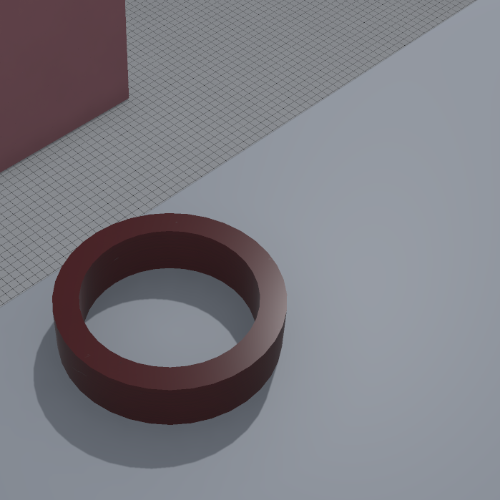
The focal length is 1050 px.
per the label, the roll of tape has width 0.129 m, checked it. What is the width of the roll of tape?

0.129 m

